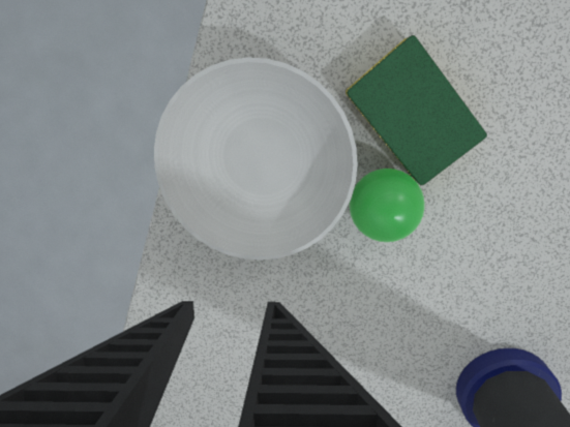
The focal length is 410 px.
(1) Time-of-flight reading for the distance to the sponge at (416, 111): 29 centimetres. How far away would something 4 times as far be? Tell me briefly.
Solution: That would be 116 centimetres.
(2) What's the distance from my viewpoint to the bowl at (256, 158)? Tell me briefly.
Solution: It's 33.3 centimetres away.
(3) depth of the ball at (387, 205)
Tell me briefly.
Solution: 28.3 centimetres.
